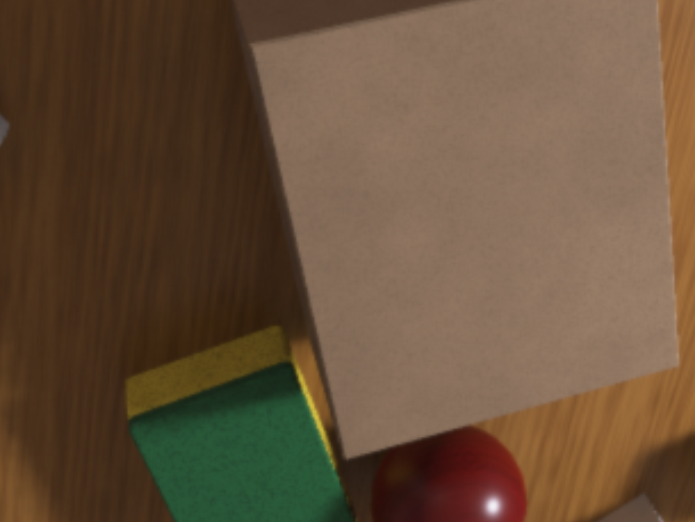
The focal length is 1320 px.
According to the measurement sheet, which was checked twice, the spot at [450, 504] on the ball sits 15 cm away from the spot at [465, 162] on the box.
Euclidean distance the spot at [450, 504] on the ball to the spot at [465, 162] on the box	15 cm.
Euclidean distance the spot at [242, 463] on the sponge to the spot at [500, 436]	11 cm.
